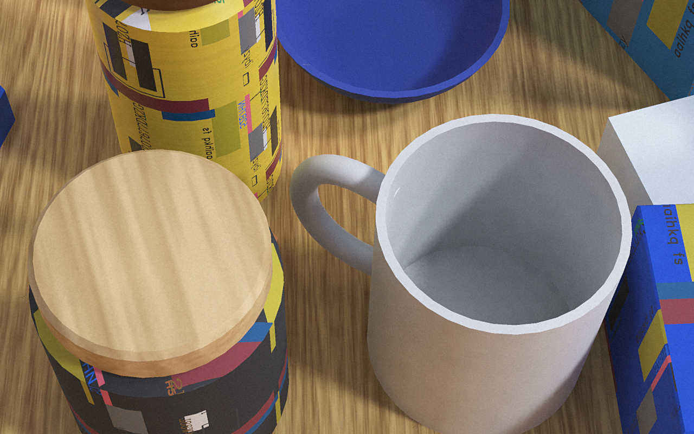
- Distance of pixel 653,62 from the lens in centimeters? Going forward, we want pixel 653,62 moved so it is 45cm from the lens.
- around 52cm
